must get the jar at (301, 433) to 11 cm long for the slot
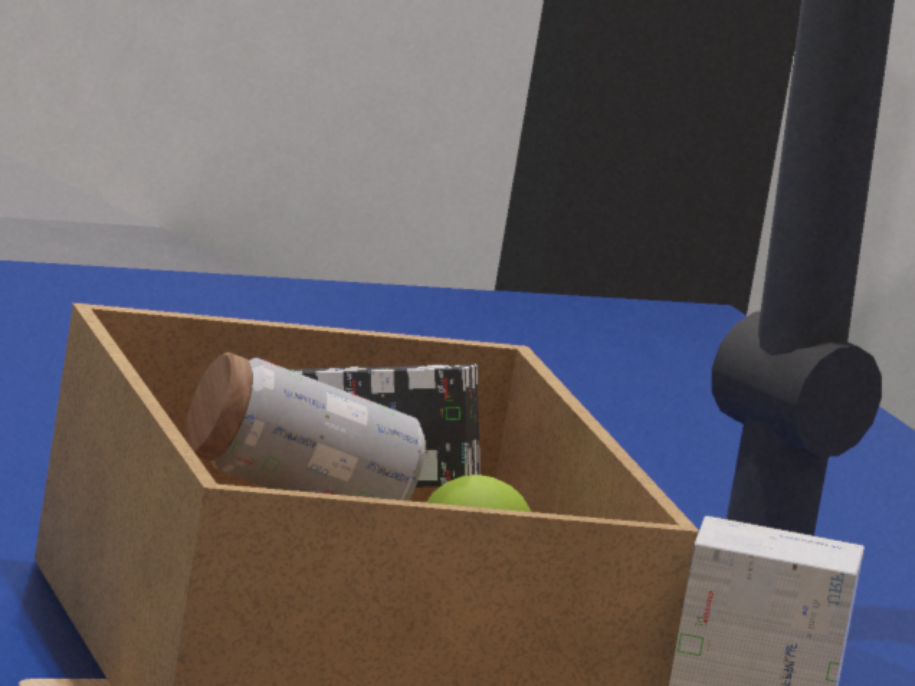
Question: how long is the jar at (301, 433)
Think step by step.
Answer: Distance: about 403.2 cm
Opposite edges: (193, 397), (416, 481)
Size in the image = sqrt((416 - 193)^2 + (481 - 397)^2) = 238 px
Focal length: about 6680 px
Real size = distance * size in the image / focal length = 403.2 * 238 / 6680 = 14.4 cm
